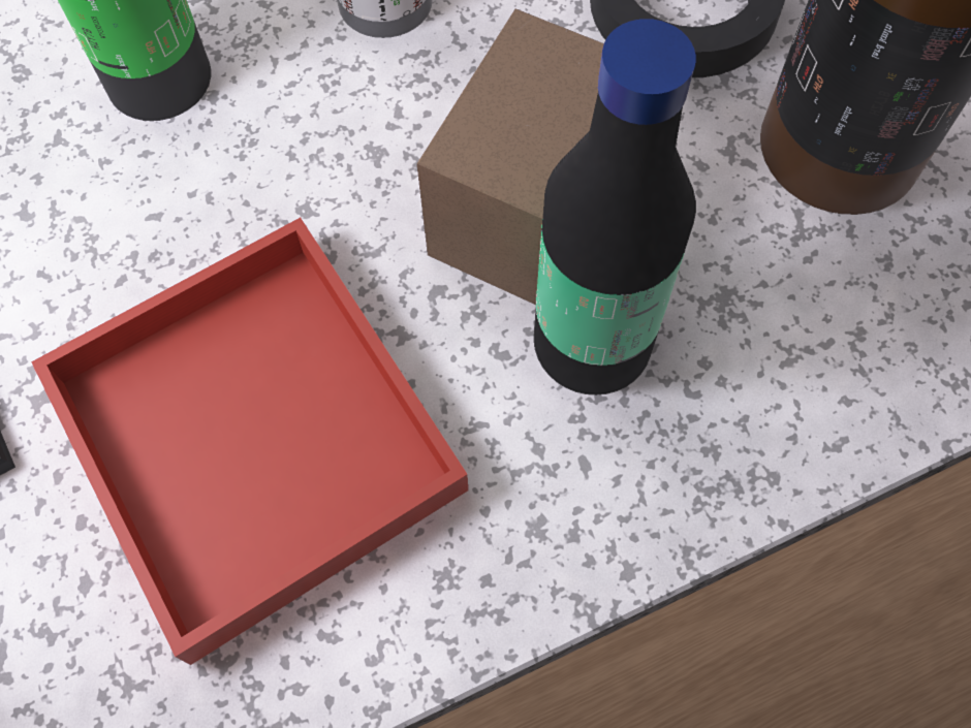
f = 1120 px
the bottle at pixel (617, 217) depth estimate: 0.41m.
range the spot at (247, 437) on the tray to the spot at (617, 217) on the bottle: 0.23m.
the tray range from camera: 0.54m.
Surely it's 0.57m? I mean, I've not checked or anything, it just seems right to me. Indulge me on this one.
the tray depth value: 0.54m.
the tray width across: 0.15m.
